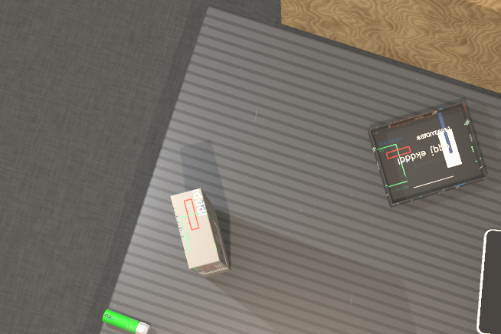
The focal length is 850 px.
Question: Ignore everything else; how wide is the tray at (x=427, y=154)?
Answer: ~0.142 metres

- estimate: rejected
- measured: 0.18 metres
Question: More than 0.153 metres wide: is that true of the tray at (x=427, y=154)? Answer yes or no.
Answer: Yes

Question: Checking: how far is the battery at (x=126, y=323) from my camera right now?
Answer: ~1.493 metres

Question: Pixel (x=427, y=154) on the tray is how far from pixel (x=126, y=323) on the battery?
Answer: ~0.613 metres

